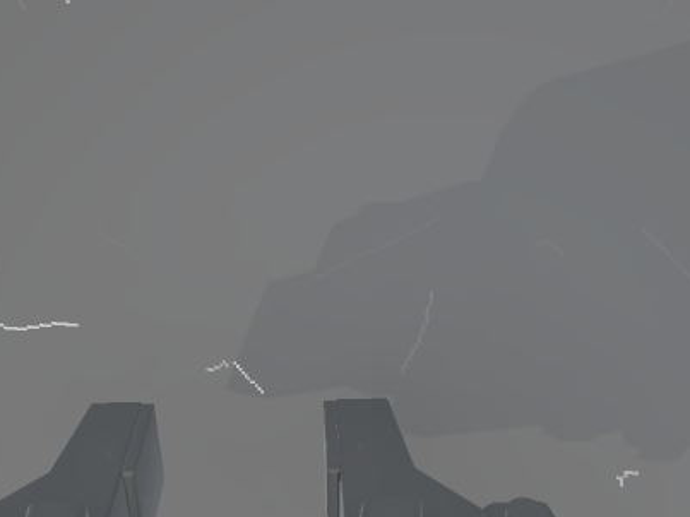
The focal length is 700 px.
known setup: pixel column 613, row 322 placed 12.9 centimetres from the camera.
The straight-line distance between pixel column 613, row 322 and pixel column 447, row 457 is 3.9 centimetres.
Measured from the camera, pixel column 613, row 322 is 12.9 centimetres away.
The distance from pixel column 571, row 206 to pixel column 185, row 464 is 9.1 centimetres.
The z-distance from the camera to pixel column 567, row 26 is 13 centimetres.
